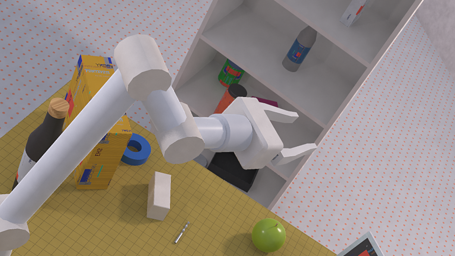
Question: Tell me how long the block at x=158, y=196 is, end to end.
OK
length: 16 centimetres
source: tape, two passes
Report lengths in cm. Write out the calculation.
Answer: True size ~ 16.0 cm (as stated)
No estimate is needed, so the answer is 16.0 cm.
